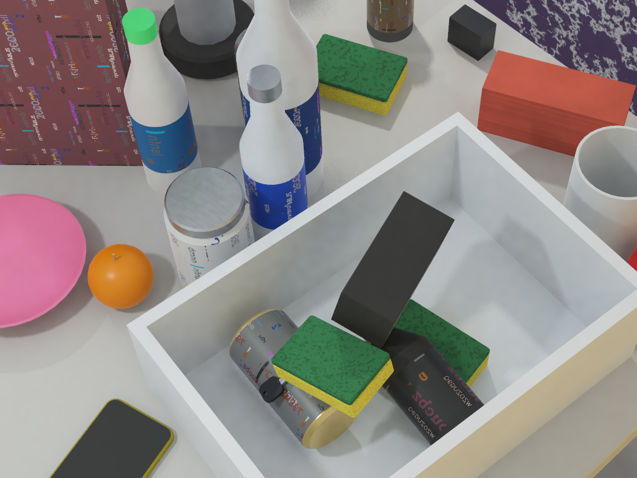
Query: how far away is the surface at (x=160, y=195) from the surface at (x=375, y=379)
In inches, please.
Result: The distance is about 14.7 in.
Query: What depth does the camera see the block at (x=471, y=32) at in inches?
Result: About 49.9 in.
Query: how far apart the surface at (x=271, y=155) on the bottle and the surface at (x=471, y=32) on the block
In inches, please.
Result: It's about 13.9 in.
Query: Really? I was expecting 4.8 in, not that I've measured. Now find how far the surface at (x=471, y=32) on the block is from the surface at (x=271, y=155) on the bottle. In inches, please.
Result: Somewhere around 13.9 in.
